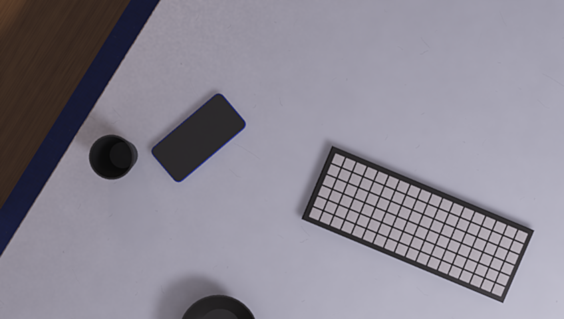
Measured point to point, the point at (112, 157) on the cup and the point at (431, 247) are 1.8 feet apart.
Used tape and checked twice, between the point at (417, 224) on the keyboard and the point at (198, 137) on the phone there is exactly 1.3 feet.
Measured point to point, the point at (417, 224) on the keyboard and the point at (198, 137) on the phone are 1.3 feet apart.
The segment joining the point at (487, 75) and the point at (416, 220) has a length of 0.9 feet.
